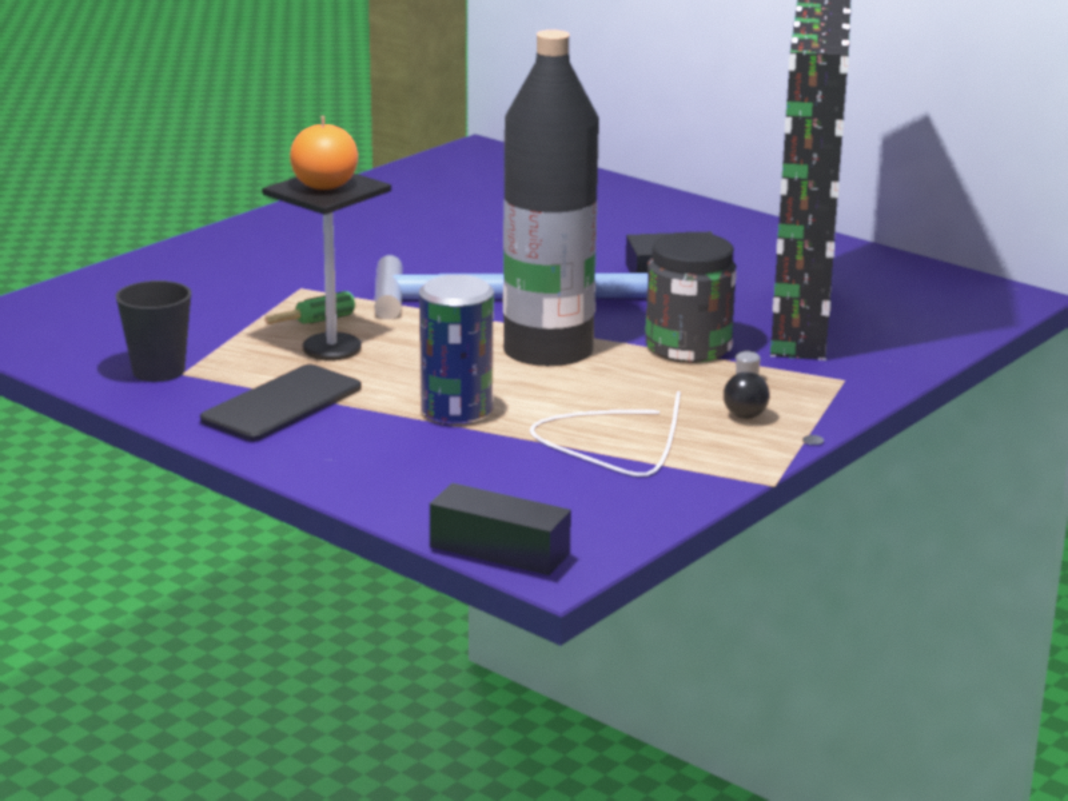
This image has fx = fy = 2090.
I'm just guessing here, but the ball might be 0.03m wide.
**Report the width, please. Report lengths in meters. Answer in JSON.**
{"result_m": 0.04}

